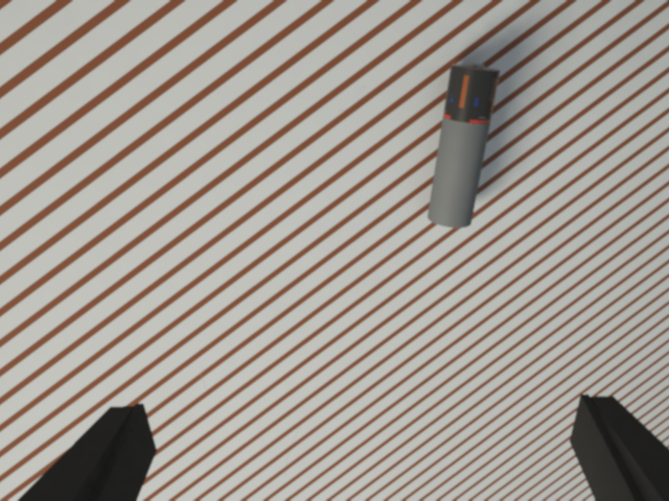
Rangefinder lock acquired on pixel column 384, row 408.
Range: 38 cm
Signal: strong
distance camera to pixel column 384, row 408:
38 cm
